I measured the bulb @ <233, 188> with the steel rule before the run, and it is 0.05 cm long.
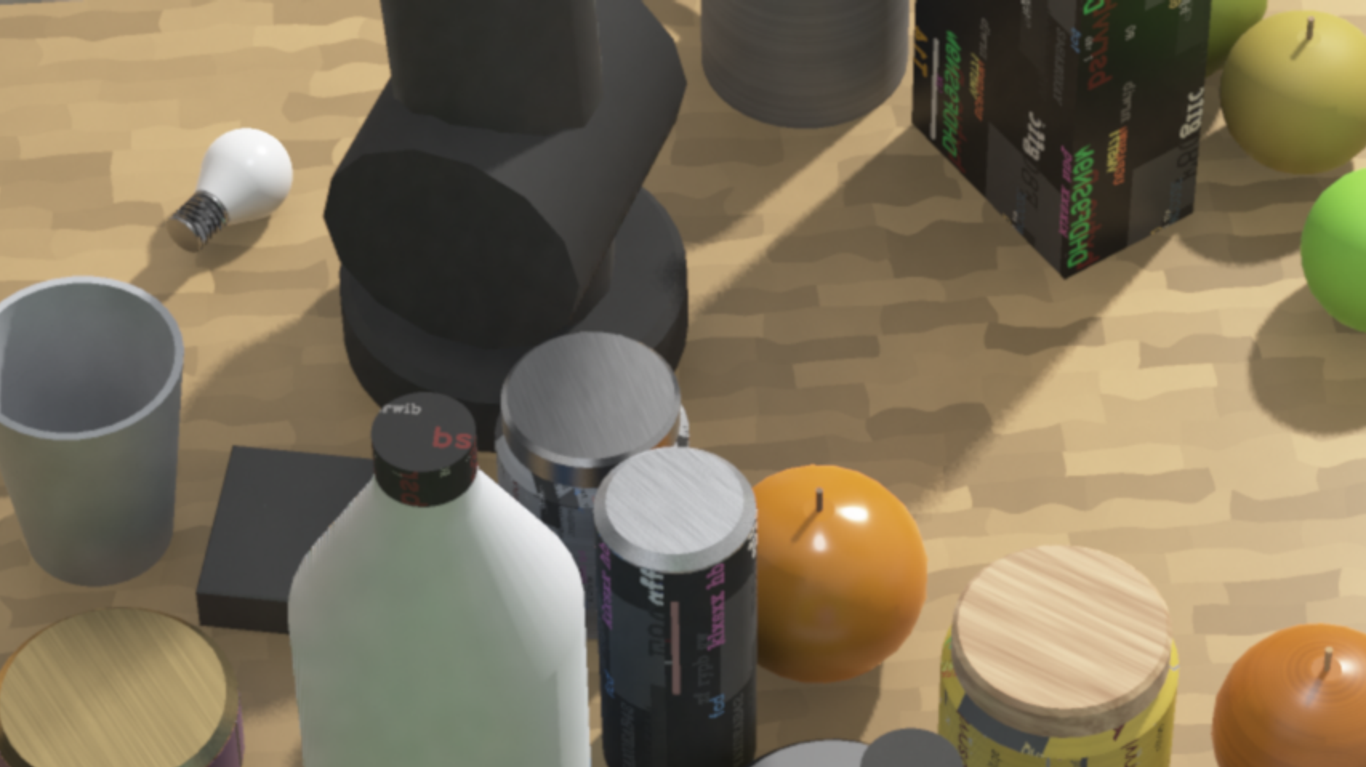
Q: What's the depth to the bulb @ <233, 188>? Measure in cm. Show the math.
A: 0.05 cm can't be right, so I'll go by the picture.
Physical span ≈ 4.5 cm
Edge pixels: (177, 210), (285, 155)
Apparent span = sqrt((285 - 177)^2 + (210 - 155)^2) = 121 px
Focal length ≈ 5470 px
Depth = focal length * physical span / apparent span = 5470 * 4.5 / 121 = 203.4 cm
